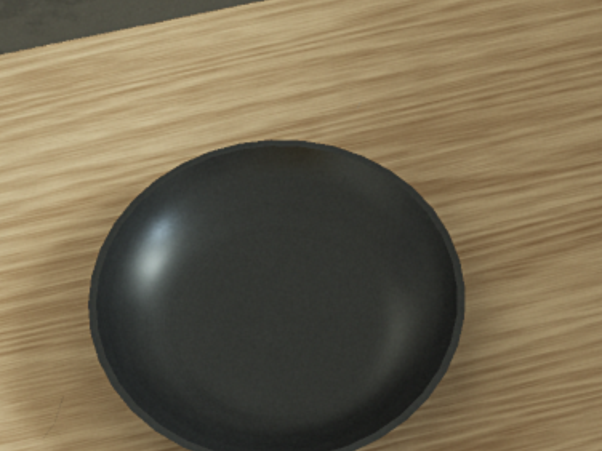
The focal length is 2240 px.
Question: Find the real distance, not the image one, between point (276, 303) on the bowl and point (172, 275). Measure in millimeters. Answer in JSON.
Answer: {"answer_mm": 42}

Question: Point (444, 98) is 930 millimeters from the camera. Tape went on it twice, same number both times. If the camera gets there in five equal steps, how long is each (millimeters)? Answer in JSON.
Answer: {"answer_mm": 186}

